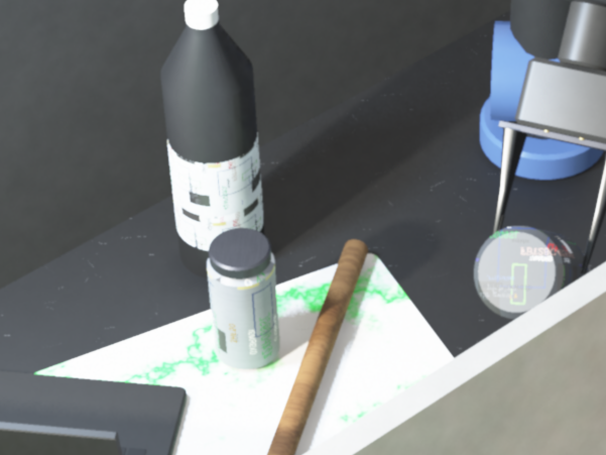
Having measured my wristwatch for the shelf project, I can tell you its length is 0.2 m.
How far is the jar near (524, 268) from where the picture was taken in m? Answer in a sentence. The jar near (524, 268) sits about 1.9 m away.
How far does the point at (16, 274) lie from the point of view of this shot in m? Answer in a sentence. The point at (16, 274) sits about 2.6 m away.
